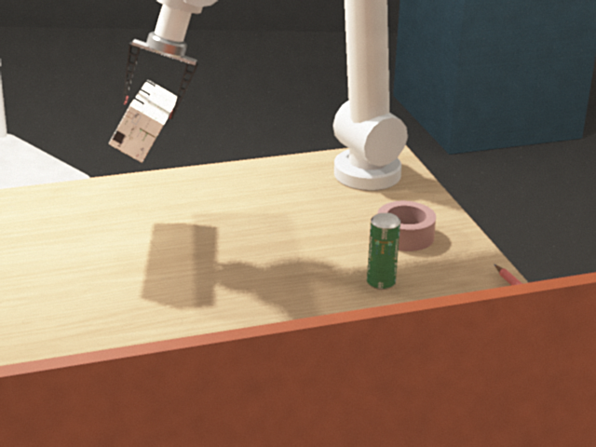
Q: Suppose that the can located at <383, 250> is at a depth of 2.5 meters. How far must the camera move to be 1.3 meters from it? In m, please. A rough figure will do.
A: 1.2 meters
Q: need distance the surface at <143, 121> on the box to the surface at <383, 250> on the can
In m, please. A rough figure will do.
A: 0.6 meters
